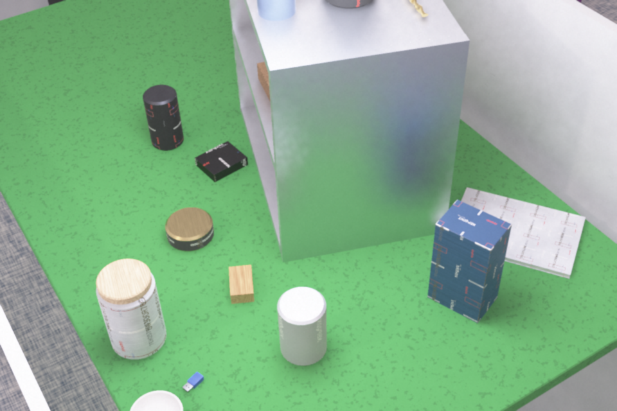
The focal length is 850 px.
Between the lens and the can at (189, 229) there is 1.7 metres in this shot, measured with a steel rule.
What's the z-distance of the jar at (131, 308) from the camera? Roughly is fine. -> 1.4 metres
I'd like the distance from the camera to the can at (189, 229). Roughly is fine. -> 1.7 metres
